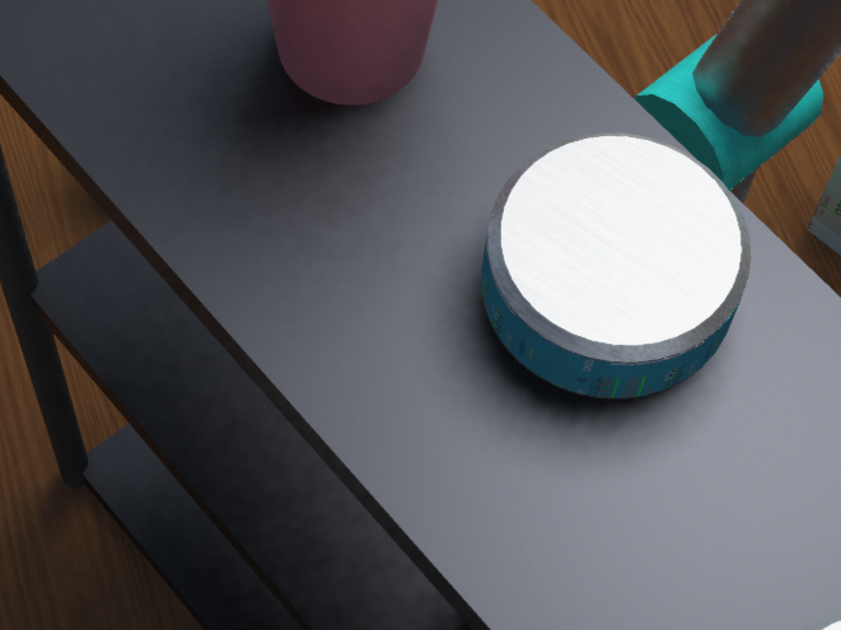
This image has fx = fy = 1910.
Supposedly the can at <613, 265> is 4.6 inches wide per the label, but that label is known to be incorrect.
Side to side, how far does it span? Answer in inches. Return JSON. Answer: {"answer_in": 3.3}
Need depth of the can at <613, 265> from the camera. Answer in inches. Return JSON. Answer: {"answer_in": 23.9}
